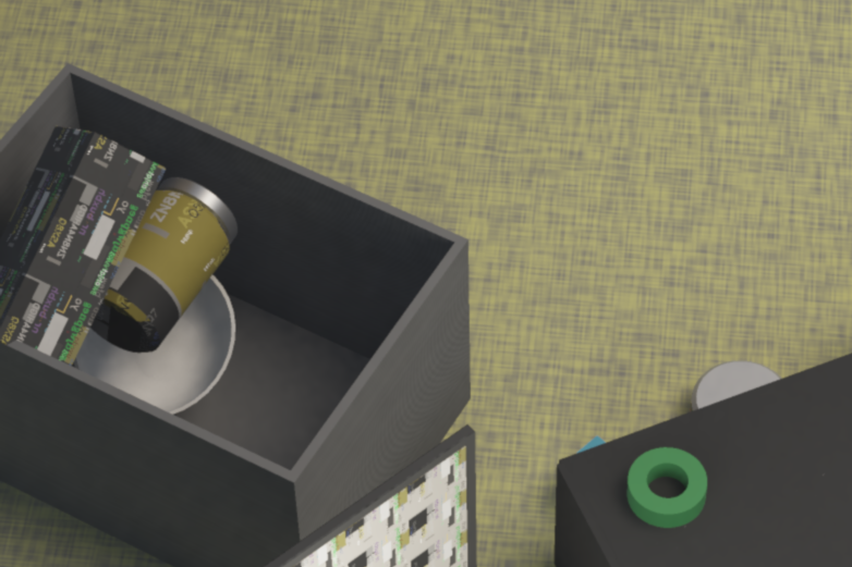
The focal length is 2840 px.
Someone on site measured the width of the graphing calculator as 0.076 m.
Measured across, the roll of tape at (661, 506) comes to 0.06 m.
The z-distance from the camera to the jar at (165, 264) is 2.26 m.
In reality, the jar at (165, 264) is 0.07 m wide.
